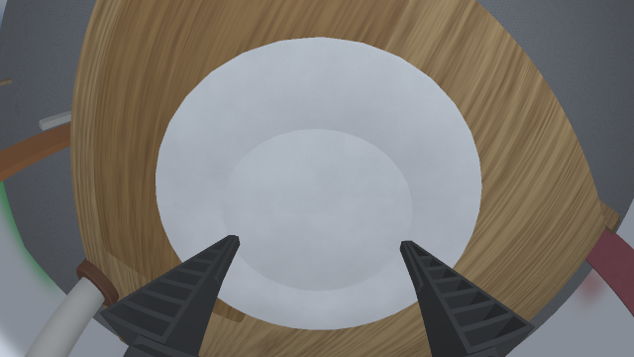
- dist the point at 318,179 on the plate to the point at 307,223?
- 1.4in
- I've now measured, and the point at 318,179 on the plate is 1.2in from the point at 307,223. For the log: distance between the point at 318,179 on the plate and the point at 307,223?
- 1.2in
